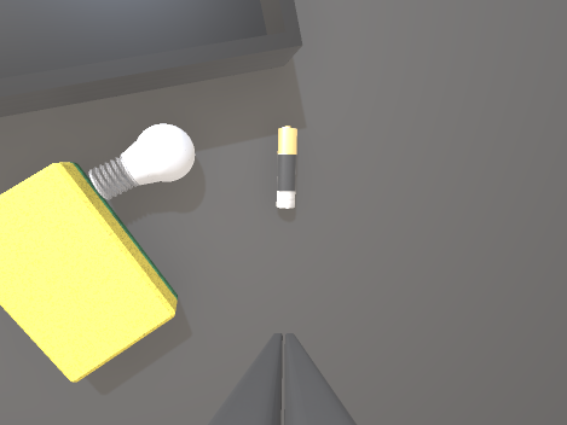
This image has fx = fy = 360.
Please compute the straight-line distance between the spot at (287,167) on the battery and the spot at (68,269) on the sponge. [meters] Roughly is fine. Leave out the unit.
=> 0.12
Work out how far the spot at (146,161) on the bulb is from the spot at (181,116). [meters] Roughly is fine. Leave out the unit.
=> 0.04
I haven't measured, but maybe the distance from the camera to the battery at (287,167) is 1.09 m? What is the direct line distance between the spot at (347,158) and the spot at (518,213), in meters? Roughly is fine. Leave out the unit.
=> 0.13
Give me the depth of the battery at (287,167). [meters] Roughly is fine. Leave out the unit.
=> 0.2
